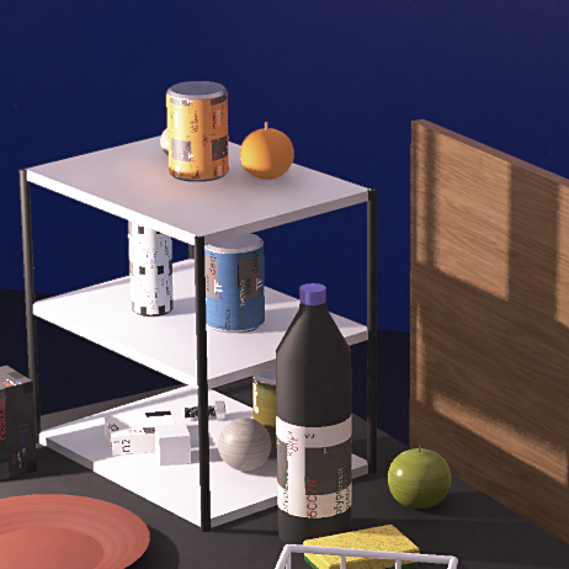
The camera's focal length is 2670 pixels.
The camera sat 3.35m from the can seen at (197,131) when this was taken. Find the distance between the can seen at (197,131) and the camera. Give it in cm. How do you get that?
Depth = 335.0 cm (your figure)
Answer: 335.0 cm
